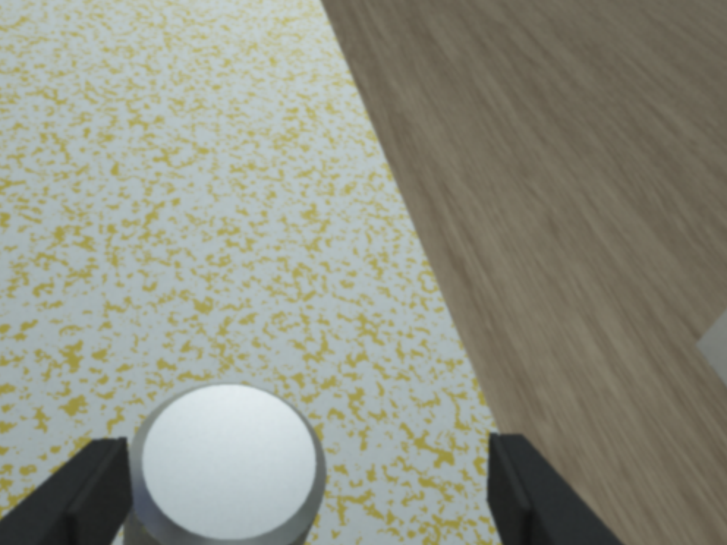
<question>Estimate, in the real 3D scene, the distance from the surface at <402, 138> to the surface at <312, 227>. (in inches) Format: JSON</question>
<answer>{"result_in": 63.8}</answer>
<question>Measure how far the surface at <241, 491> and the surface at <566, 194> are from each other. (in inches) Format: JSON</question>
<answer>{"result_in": 78.9}</answer>
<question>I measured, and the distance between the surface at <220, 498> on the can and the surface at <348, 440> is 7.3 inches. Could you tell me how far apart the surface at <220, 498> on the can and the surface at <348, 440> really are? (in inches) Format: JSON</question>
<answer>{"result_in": 7.3}</answer>
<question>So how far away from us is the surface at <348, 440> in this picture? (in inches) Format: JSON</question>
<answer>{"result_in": 13.4}</answer>
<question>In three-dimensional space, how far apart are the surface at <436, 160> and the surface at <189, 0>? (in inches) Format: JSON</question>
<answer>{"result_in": 52.8}</answer>
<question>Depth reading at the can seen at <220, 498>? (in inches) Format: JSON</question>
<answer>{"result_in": 6.3}</answer>
